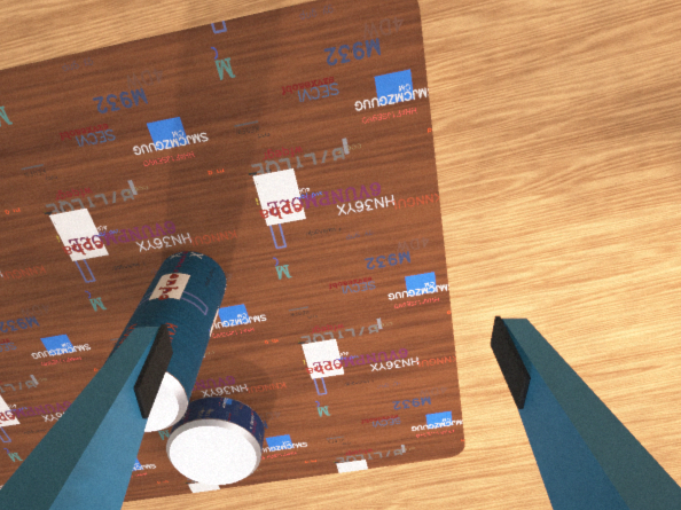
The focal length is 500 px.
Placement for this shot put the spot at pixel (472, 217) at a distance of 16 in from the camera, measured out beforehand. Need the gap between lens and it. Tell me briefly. According to the information above, 16 in.
